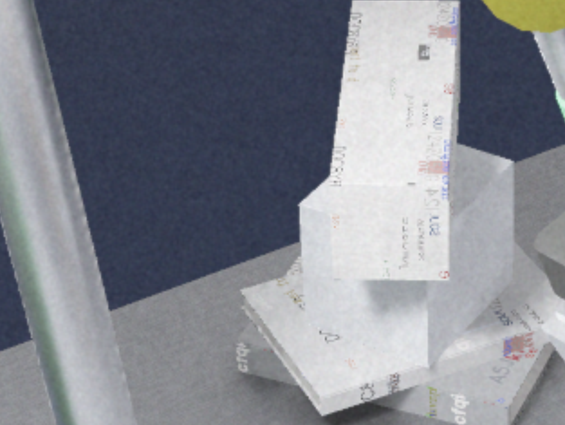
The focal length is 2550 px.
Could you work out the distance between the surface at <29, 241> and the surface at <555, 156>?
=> I'd say 0.69 m.
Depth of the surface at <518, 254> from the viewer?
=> Estimated at 1.67 m.
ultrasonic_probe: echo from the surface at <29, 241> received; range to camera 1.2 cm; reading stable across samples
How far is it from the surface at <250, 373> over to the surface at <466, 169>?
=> About 0.2 m.
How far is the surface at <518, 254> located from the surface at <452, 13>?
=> About 0.17 m.
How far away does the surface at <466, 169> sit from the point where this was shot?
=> The depth is 1.59 m.
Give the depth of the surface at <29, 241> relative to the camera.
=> 1.2 cm can't be right. It looks like about 1.22 m.
